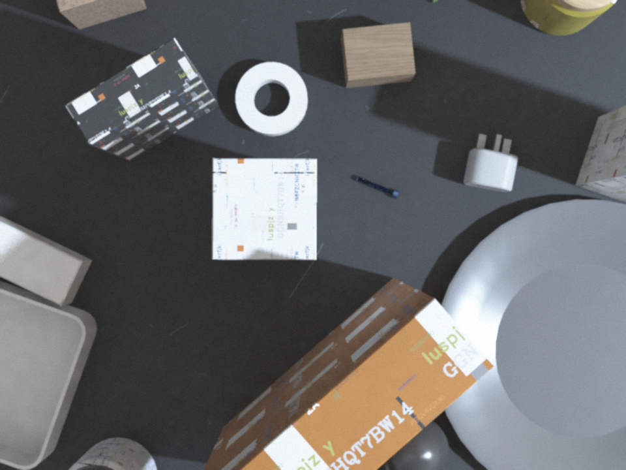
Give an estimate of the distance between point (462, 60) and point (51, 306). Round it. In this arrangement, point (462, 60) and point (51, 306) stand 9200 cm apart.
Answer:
That 9200 cm doesn't fit this picture. I'd estimate 41 cm.
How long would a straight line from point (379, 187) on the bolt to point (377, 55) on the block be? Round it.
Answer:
Approx. 12 cm.
